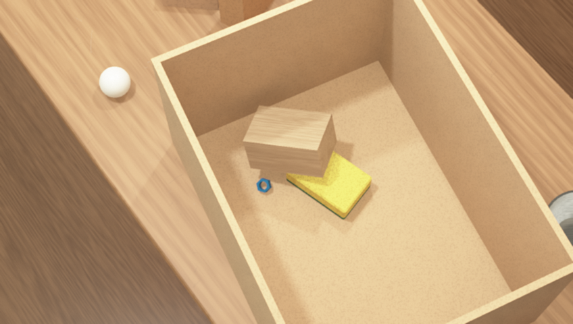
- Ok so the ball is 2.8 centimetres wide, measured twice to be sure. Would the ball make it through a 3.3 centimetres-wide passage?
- Yes
